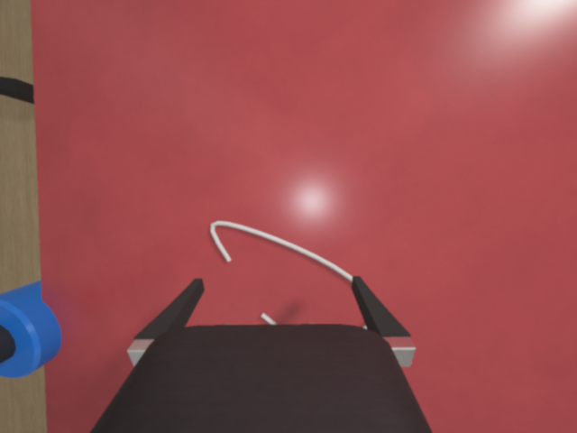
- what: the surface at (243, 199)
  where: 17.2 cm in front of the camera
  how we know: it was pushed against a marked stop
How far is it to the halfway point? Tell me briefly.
It works out to 8.6 cm.
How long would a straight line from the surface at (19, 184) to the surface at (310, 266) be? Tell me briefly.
Going straight from the surface at (19, 184) to the surface at (310, 266) covers 210.9 cm.
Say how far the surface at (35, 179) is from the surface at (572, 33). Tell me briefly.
Measured point to point, the surface at (35, 179) and the surface at (572, 33) are 213.3 cm apart.
